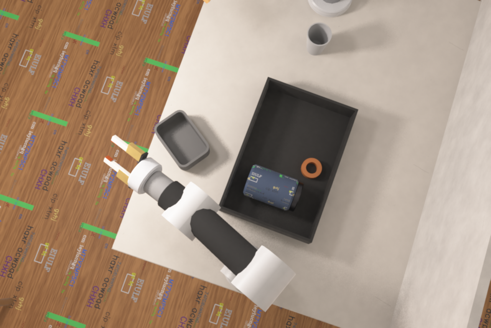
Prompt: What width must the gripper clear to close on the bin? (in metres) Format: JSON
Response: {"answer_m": 0.1}

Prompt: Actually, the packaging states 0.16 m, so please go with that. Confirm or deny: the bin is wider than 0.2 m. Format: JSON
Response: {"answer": false}

